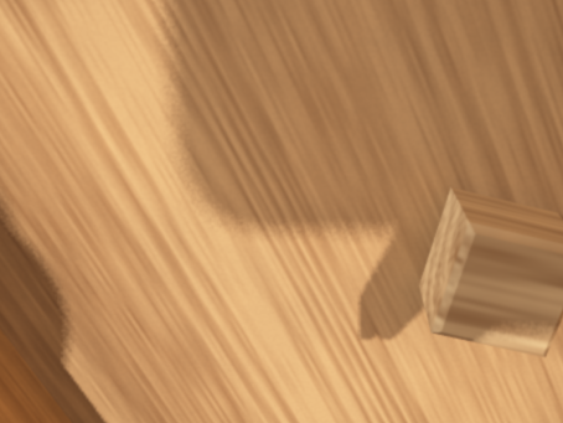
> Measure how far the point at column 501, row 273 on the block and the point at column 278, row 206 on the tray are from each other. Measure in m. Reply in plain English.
I get 0.052 meters.
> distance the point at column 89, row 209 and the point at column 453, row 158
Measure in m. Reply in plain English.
They're about 0.082 meters apart.
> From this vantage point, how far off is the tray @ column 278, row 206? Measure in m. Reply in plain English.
0.148 meters.
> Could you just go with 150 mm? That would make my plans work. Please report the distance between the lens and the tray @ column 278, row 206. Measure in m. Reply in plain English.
Roughly 0.148 meters from the viewpoint.
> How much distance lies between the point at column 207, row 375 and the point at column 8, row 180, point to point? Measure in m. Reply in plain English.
Approximately 0.065 meters.
